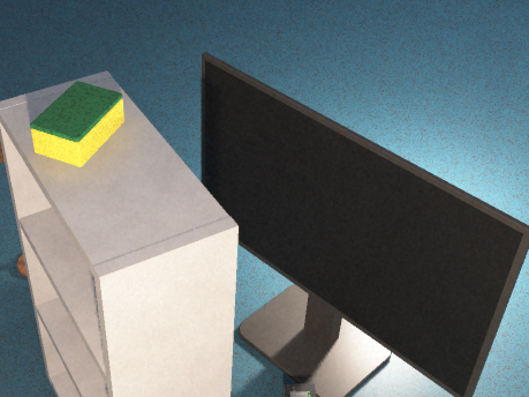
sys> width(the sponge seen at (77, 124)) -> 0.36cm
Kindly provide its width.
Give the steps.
0.36cm can't be right, so I'll go by the picture.
Depth: about 92.0 cm
Opposite edges: (55, 101), (101, 144)
Size in the image = sqrt((101 - 55)^2 + (144 - 101)^2) = 63 px
Focal length: about 820 px
Real size = depth * size in the image / focal length = 92.0 * 63 / 820 = 7.1 cm
